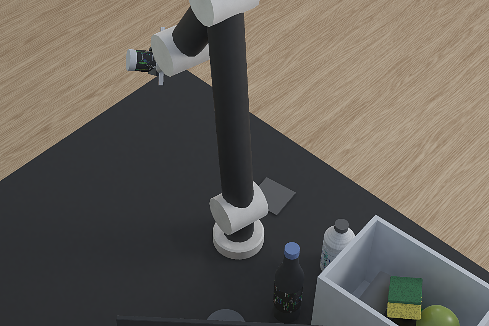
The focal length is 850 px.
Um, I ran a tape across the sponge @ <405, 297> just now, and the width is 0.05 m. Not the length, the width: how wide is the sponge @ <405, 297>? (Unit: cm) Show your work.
Real span = 5.0 cm, as given
So the width is 5.0 cm.
